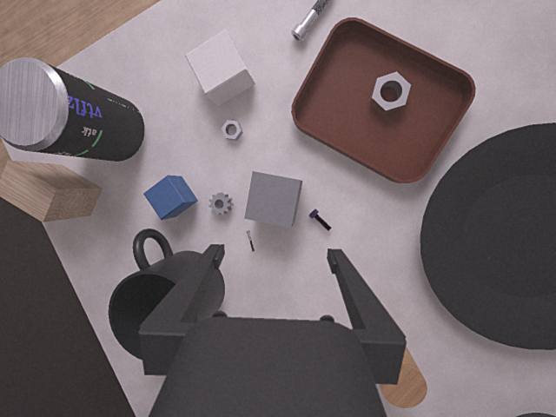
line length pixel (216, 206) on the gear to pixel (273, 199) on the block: 3.2 inches
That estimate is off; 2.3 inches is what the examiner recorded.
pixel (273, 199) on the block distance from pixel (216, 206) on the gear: 2.3 inches
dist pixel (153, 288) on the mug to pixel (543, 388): 12.5 inches
